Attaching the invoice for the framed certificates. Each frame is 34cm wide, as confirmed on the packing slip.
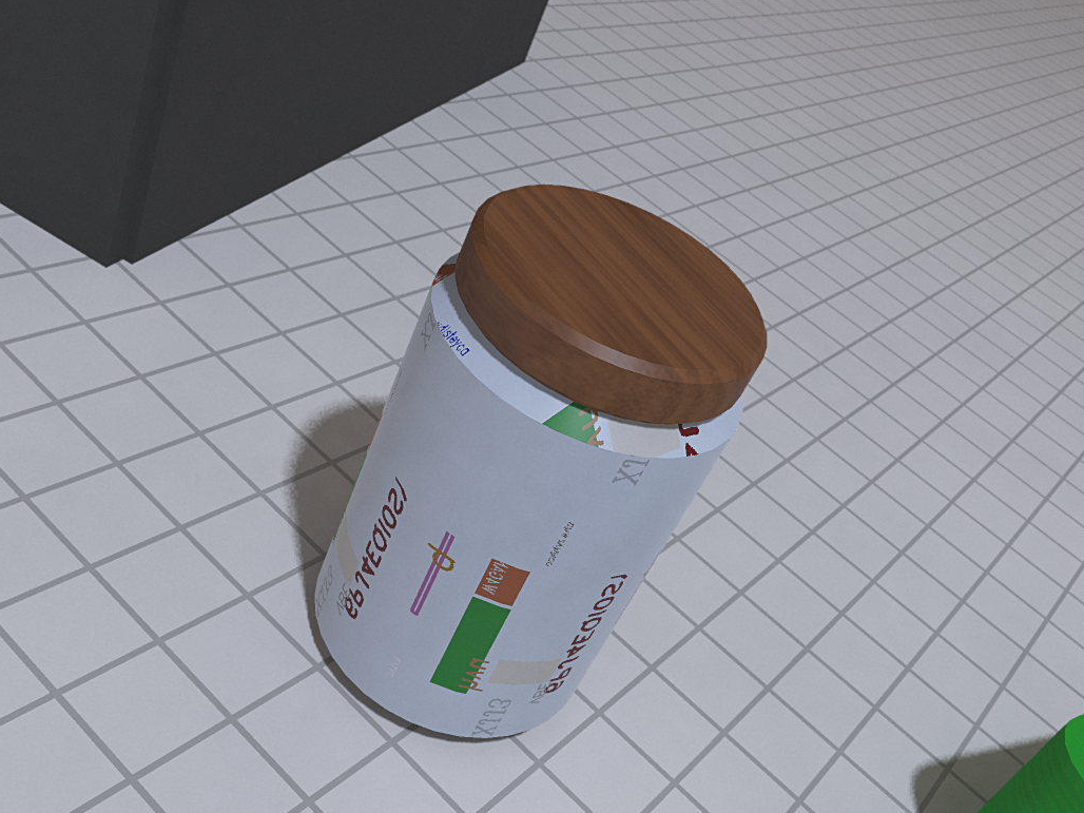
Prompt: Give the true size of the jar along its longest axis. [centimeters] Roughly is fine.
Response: 14

